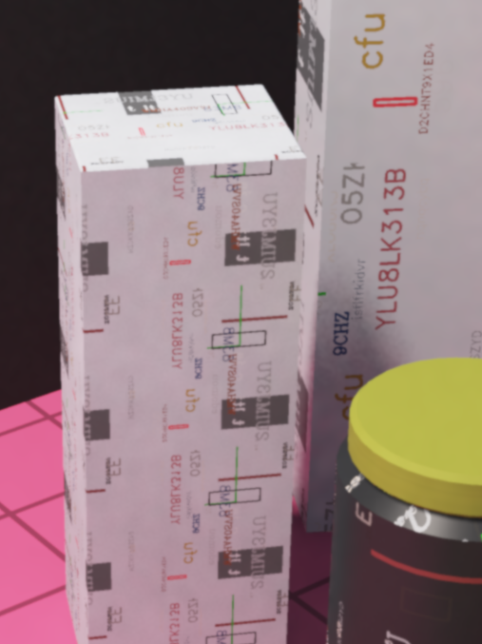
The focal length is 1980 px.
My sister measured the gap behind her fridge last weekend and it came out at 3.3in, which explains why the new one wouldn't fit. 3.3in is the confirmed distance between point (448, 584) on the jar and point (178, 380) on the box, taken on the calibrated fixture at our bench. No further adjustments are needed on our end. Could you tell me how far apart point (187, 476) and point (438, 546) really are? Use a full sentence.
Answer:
From point (187, 476) to point (438, 546) it is 3in.
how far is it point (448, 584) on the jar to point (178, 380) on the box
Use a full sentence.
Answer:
Measured point to point, point (448, 584) on the jar and point (178, 380) on the box are 3.3in apart.
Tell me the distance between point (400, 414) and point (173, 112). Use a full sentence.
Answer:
A string stretched from point (400, 414) to point (173, 112) would measure 3.7in.
